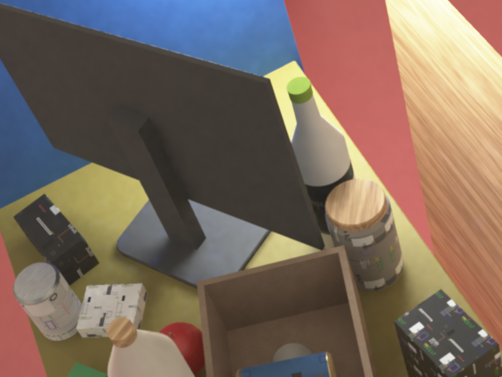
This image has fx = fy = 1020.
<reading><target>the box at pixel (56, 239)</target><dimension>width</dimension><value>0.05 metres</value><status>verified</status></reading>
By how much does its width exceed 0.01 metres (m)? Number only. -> 0.04
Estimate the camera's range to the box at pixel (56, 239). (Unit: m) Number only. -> 1.21
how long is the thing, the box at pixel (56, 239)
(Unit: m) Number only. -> 0.11
